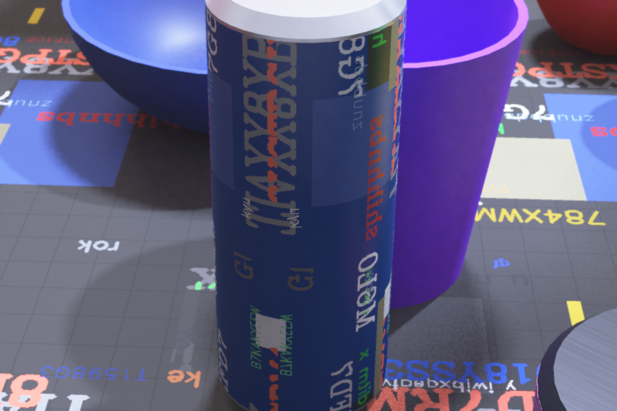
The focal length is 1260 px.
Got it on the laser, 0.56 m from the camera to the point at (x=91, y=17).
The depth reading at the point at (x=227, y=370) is 0.387 m.
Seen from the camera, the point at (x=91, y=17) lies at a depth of 0.56 m.
